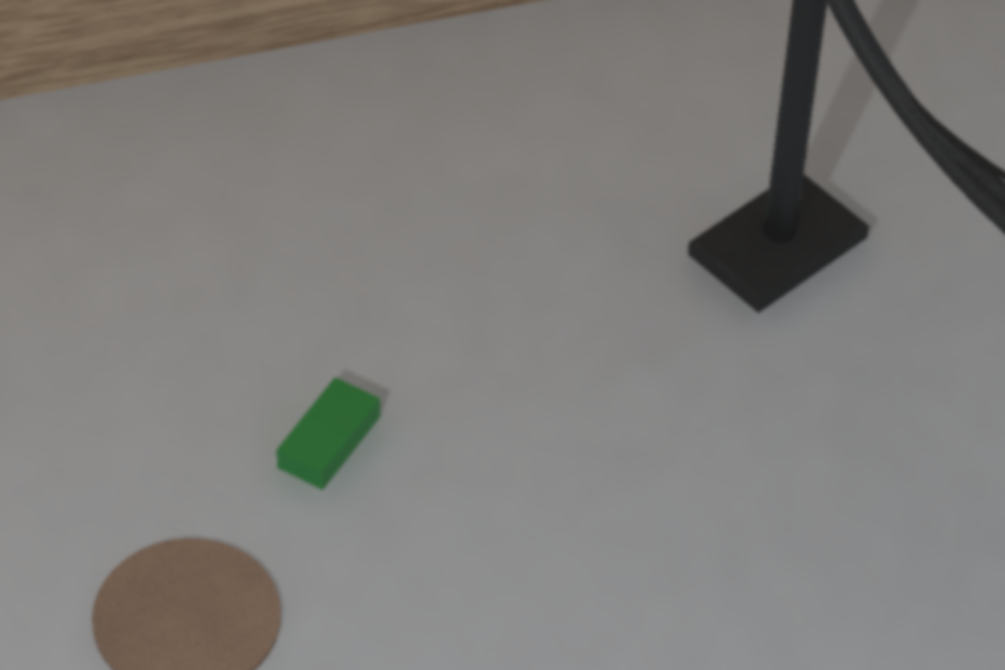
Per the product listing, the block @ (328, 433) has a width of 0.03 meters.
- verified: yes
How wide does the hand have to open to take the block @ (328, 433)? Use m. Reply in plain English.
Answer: 0.03 meters wide.
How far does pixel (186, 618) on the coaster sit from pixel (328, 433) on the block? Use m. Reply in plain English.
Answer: Straight line: 0.12 meters.
